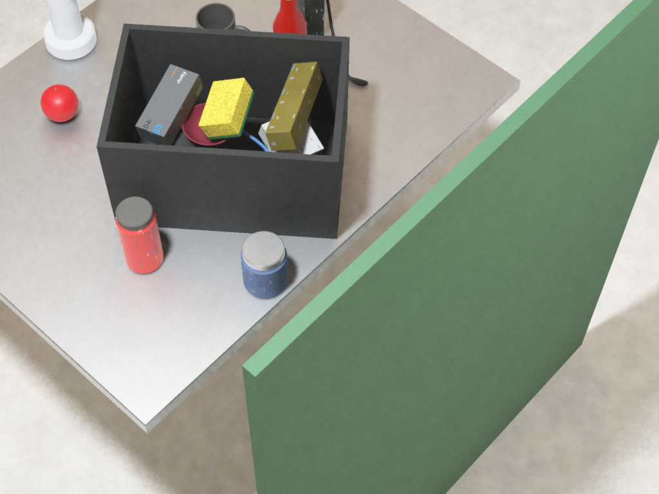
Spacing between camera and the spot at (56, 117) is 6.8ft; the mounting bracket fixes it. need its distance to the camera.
6.8ft
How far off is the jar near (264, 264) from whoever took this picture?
6ft
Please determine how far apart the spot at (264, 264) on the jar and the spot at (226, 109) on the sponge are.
0.8ft
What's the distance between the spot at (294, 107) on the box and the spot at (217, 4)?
1.1ft
